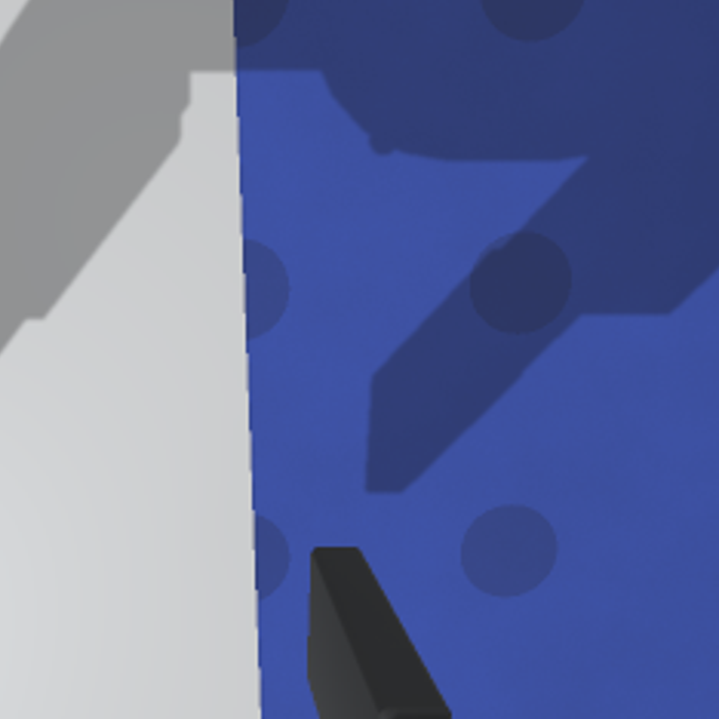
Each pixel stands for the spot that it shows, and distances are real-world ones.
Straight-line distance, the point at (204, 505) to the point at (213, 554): 11 millimeters.
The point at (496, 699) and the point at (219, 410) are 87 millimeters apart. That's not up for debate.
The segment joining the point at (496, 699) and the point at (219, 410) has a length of 87 millimeters.
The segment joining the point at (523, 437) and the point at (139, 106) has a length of 101 millimeters.
